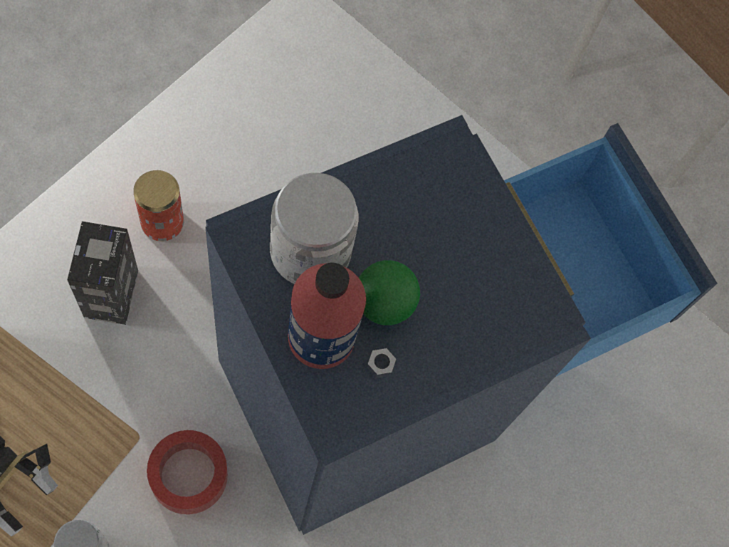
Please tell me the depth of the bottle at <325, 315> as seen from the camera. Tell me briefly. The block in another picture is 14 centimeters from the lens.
About 104 centimeters.
